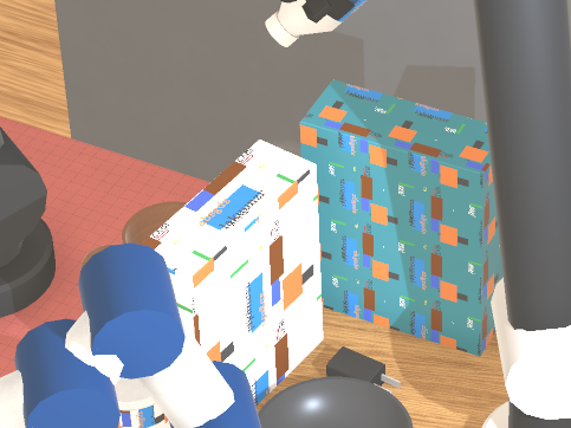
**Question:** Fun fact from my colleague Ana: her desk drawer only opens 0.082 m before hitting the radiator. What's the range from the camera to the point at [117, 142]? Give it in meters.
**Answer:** around 2.66 m

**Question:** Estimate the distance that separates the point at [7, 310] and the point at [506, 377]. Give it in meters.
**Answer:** around 0.48 m

